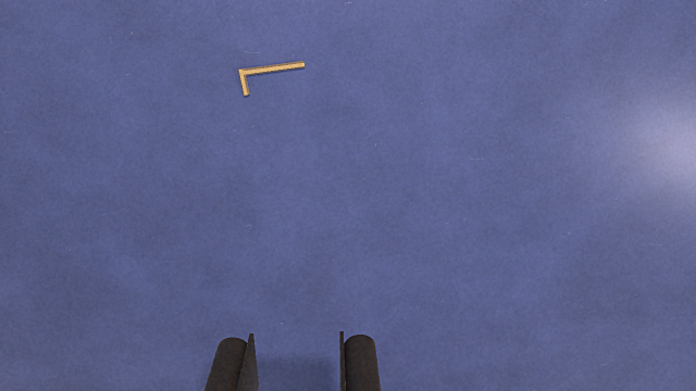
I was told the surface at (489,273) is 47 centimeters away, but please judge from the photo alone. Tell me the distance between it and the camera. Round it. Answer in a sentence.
Relative to the camera, the surface at (489,273) sits at a depth of 42 centimeters.
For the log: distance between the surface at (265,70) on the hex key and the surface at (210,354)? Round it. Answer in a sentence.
In the real scene, the surface at (265,70) on the hex key and the surface at (210,354) are separated by 28 centimeters, point to point.
